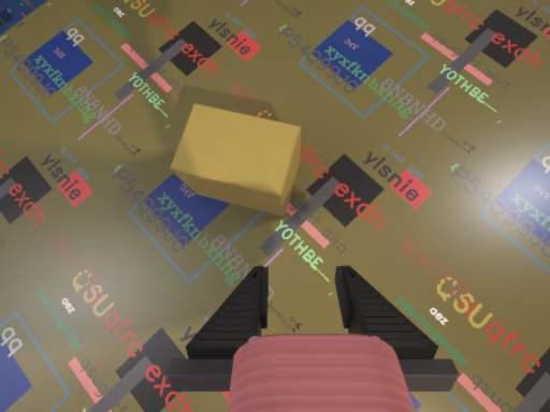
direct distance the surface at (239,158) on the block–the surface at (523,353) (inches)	8.6
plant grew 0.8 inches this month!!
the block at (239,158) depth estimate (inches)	7.6
